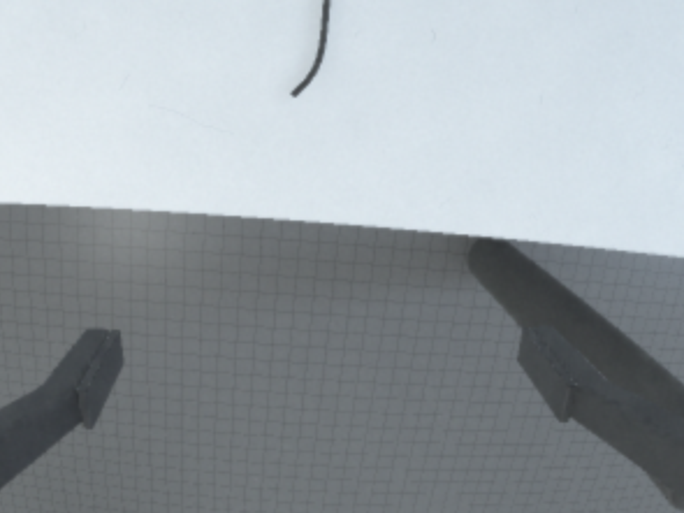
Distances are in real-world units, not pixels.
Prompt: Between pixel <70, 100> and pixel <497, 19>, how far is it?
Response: approximately 27.6 centimetres

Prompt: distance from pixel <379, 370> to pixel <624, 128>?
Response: approximately 82.9 centimetres

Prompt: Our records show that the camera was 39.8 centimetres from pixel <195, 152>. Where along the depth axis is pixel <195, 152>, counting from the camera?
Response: 39.8 centimetres

